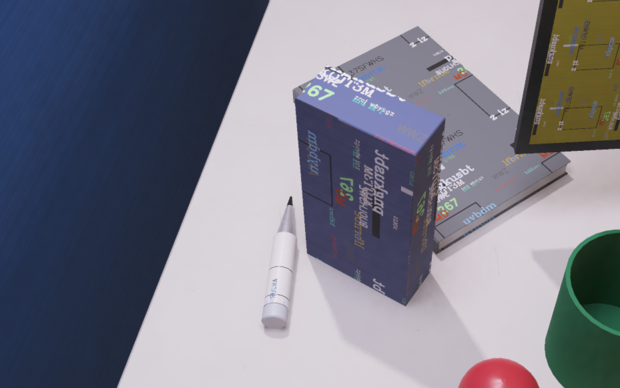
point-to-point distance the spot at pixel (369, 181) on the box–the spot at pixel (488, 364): 14 centimetres
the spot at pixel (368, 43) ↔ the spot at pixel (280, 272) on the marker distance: 28 centimetres
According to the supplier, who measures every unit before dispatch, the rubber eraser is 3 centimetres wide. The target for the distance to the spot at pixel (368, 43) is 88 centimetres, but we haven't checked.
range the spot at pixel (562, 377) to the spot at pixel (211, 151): 35 centimetres
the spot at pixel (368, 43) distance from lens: 91 centimetres
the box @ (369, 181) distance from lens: 64 centimetres
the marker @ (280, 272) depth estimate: 73 centimetres
